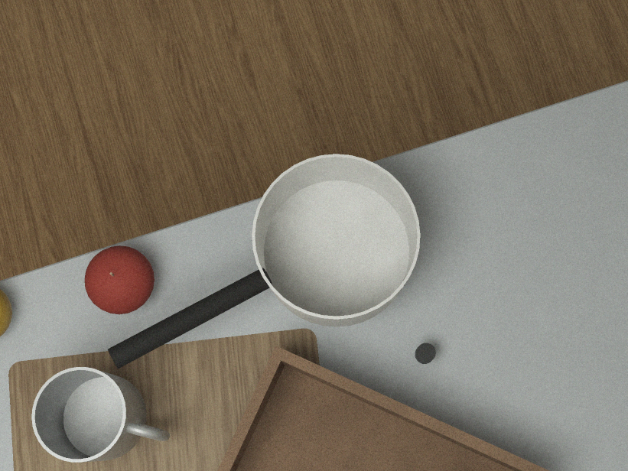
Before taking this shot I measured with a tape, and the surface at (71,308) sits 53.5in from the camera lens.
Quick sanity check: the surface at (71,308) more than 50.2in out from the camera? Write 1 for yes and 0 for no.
1
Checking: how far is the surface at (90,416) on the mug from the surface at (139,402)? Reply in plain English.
Straight line: 2.9in.
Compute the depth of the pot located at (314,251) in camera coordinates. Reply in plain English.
It's 53.6in away.
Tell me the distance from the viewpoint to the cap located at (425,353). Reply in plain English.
Depth: 51.6in.
